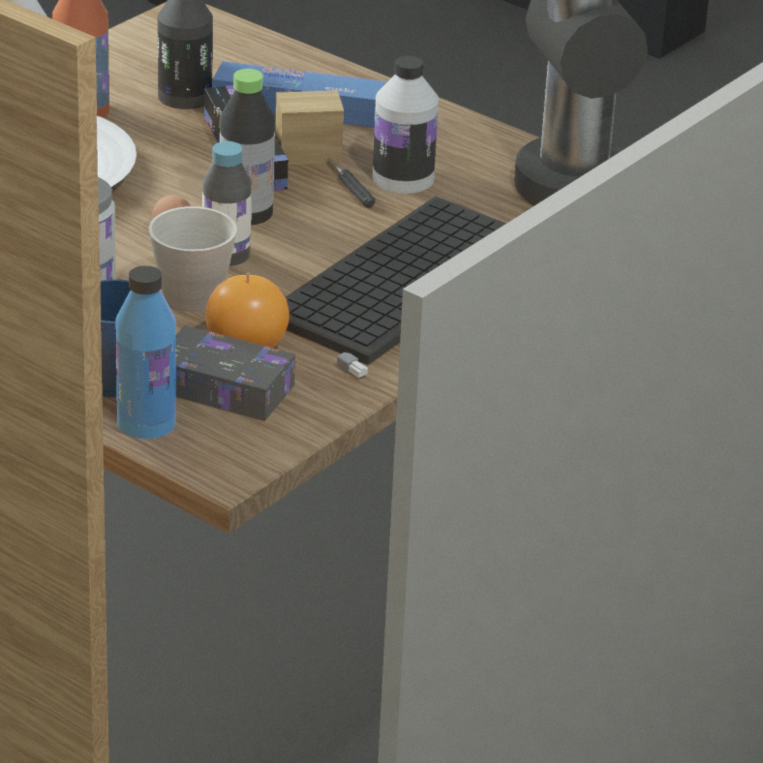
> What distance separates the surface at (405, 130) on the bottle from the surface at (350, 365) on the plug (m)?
0.37 m
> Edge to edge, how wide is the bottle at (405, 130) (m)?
0.07 m
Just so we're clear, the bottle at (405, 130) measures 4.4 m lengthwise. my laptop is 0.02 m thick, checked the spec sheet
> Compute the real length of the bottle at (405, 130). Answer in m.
About 0.15 m, going by the photo. Is 4.4 m a typo?
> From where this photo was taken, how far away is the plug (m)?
2.67 m
